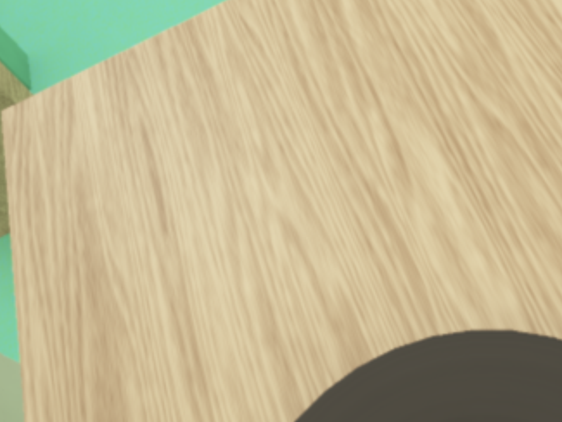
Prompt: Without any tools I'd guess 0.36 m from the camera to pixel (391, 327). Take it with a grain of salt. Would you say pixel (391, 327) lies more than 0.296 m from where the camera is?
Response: Yes.

